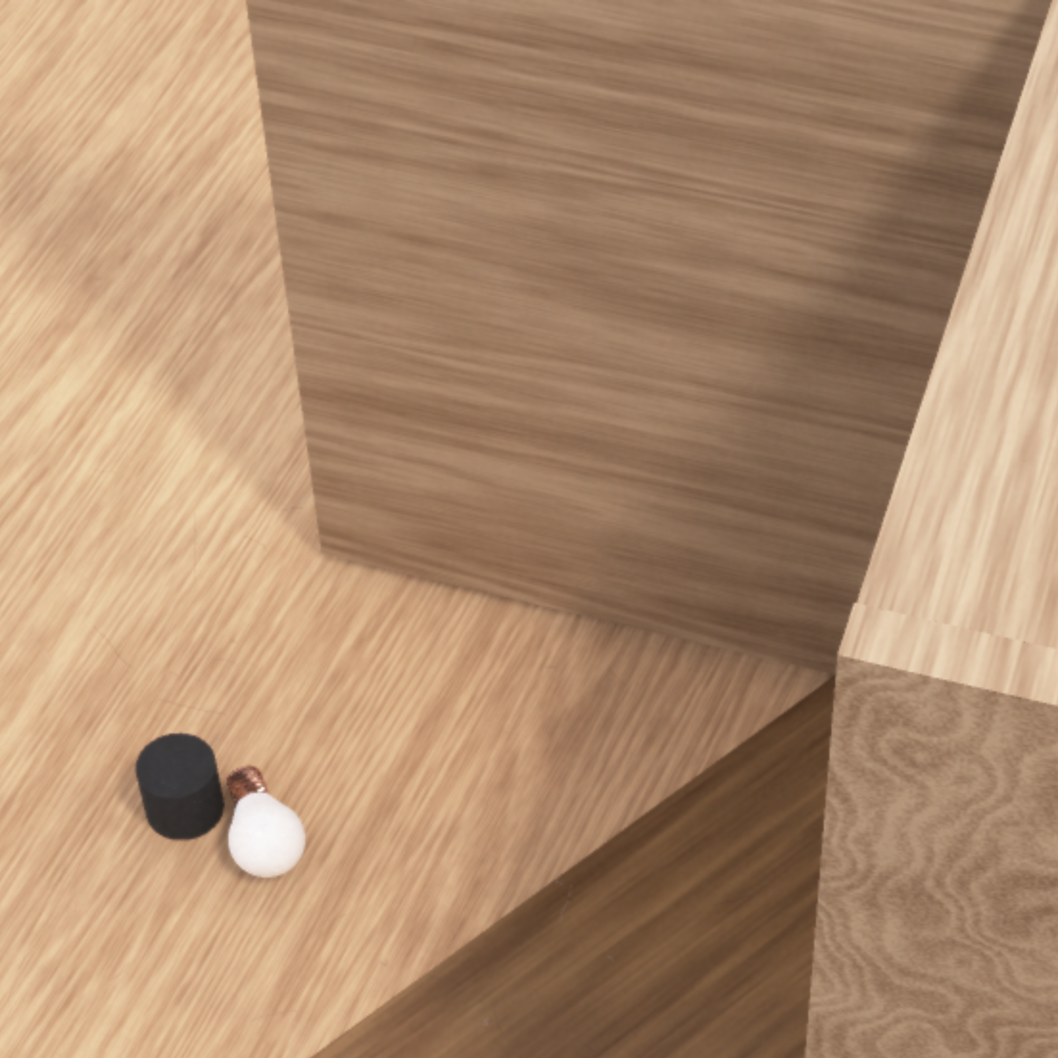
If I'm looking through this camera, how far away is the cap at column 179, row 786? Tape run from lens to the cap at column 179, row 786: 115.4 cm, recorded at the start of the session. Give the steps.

Depth: about 115.4 cm (given)
There's nothing to calculate: the depth is 115.4 cm.
